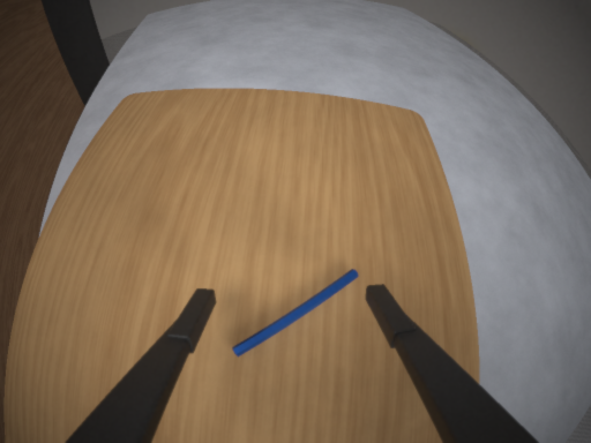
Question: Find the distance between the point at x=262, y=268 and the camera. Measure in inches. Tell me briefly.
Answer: That's 5.9 inches.

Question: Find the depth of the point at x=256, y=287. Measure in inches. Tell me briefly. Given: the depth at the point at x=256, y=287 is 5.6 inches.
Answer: It's 5.6 inches away.

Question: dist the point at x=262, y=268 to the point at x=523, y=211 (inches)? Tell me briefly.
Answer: It comes to 10 inches.

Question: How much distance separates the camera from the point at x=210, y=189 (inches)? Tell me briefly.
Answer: The depth is 6.8 inches.

